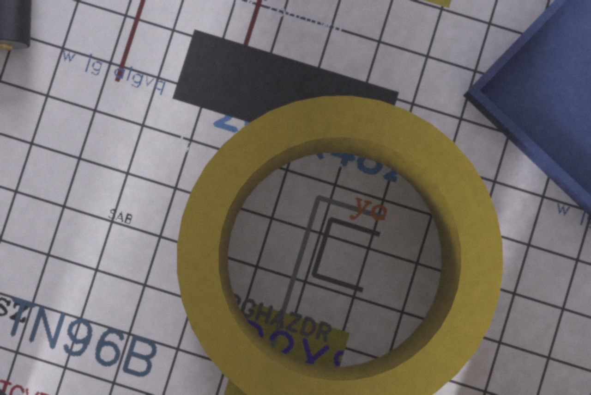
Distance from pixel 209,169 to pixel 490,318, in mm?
99
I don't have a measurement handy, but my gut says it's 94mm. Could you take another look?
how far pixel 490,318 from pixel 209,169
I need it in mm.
99
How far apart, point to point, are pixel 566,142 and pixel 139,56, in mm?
155
